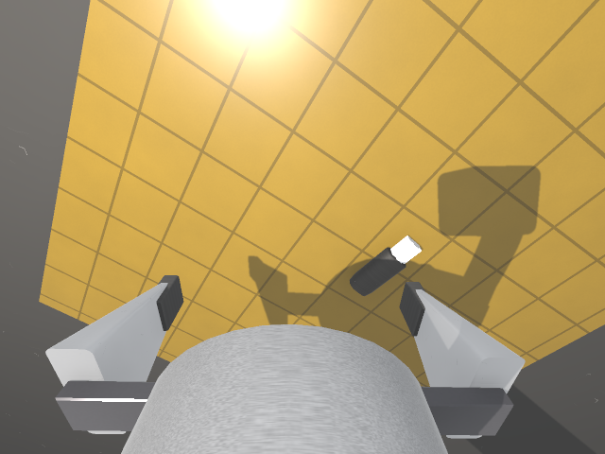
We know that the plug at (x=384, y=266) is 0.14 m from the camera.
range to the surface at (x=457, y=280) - 0.15 m
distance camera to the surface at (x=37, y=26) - 0.11 m
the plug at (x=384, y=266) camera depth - 0.14 m
